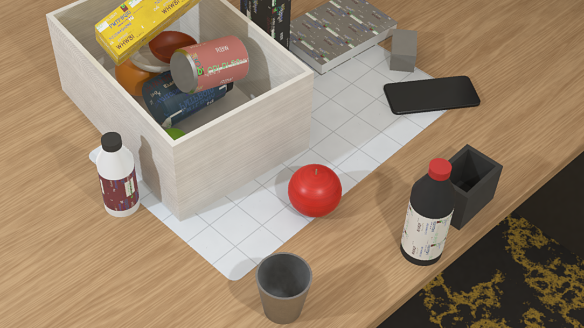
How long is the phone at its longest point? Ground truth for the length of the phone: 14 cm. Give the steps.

Physical size = 14.0 cm (from the question)
Answer: 14.0 cm
